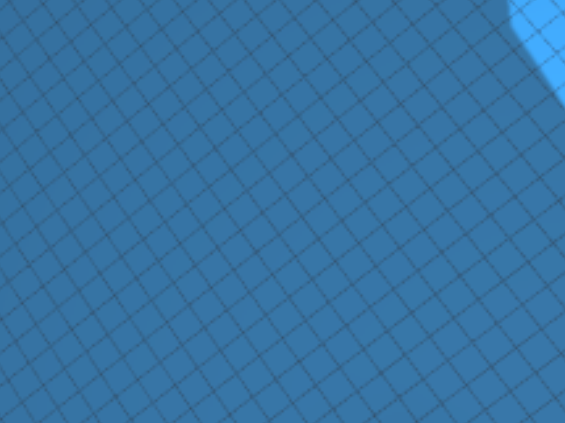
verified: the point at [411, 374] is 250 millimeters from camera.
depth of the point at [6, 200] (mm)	290
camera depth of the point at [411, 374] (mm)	250
